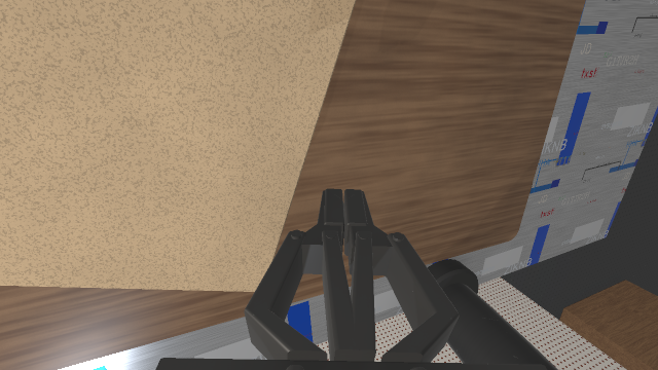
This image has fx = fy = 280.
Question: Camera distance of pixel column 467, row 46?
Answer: 0.228 metres

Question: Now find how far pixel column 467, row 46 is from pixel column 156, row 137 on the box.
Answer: 0.235 metres

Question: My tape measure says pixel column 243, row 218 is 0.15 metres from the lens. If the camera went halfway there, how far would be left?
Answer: 0.075 metres

